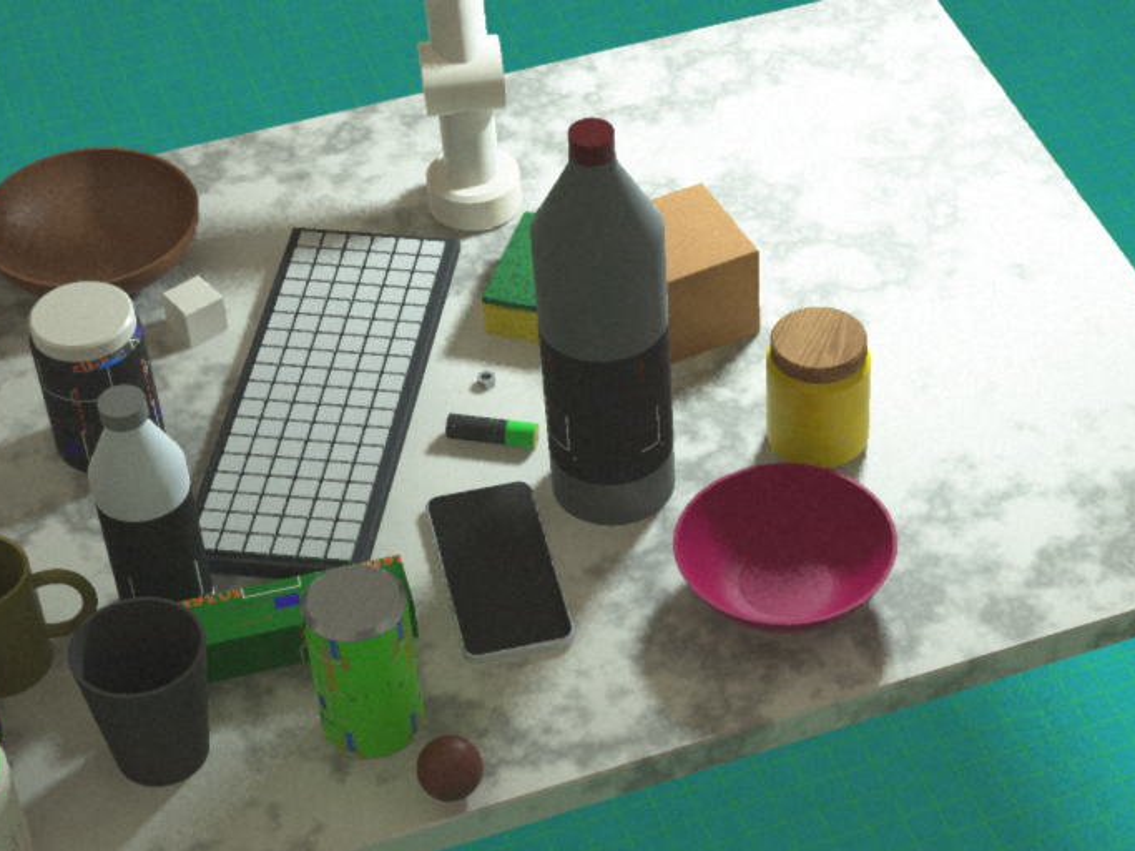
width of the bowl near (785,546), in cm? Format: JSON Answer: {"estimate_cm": 15}
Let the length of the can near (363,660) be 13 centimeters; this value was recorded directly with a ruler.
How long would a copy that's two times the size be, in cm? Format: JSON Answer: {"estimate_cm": 26}
